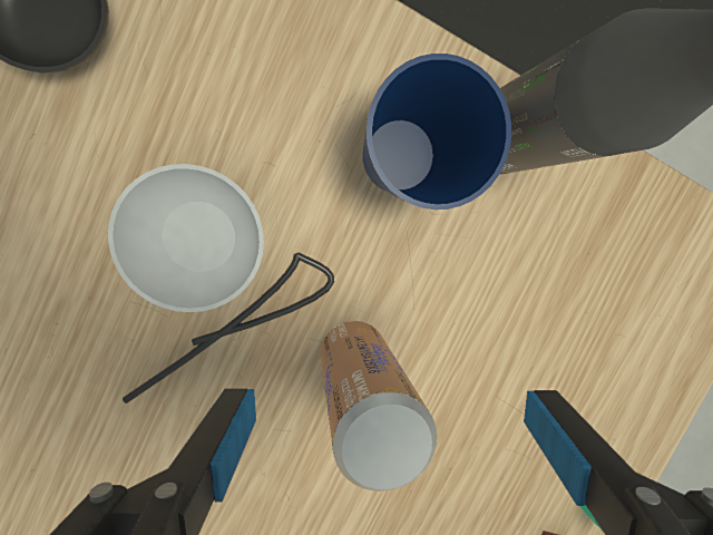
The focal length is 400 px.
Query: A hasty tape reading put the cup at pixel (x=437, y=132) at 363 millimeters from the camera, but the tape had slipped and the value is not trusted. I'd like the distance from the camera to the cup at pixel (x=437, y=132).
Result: 288 millimeters.
